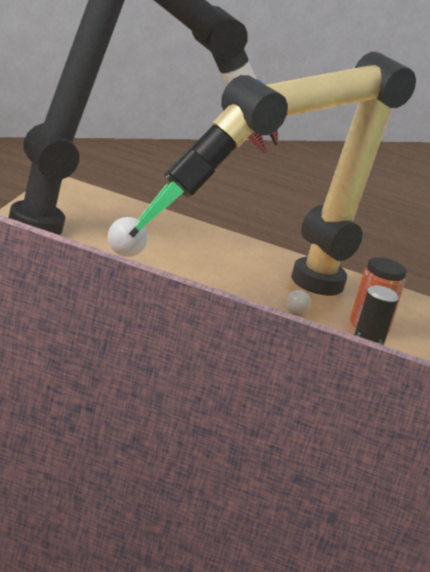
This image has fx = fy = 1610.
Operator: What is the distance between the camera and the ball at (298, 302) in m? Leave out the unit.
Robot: 2.84
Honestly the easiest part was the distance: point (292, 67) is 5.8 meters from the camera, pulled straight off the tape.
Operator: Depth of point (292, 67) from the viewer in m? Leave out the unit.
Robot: 5.8
